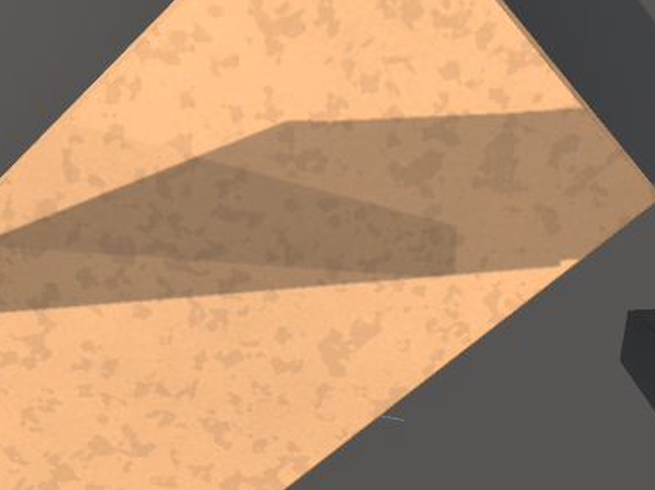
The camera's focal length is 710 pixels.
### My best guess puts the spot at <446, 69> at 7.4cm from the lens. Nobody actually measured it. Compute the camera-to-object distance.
The spot at <446, 69> sits about 9cm away.

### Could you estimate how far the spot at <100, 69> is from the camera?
Looks like 10.8cm.

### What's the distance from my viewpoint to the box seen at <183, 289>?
About 10cm from the camera.

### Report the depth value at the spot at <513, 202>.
9.9cm, roughly.

